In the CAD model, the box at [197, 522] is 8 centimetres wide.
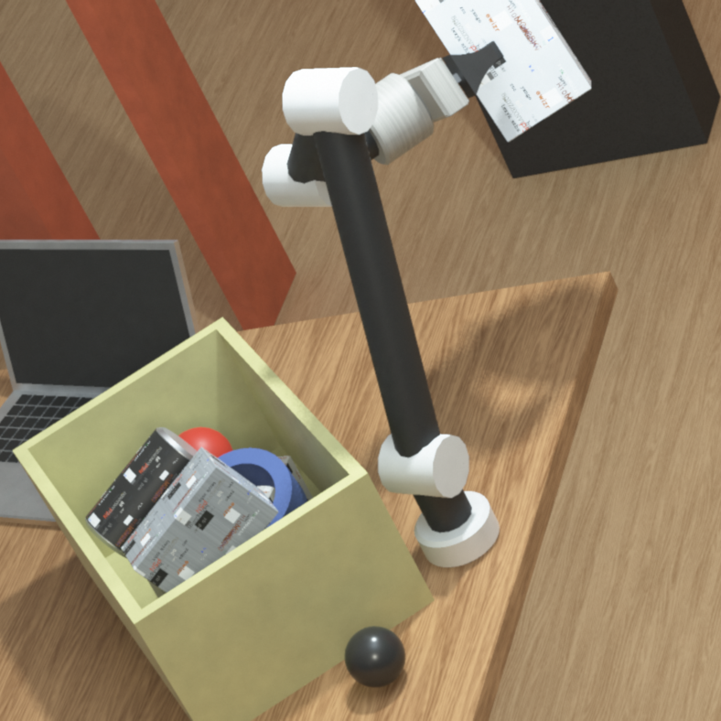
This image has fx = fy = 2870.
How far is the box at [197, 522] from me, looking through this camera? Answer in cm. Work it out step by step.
Actual span = 8.0 cm (given)
Edge pixels: (159, 499), (226, 553)
Span in pixels = √((226 − 159)² + (553 − 499)²) = 86 px
Distance from the camera = focal length × actual span ÷ span in pixels = 2870 × 8.0 ÷ 86 = 267.0 cm
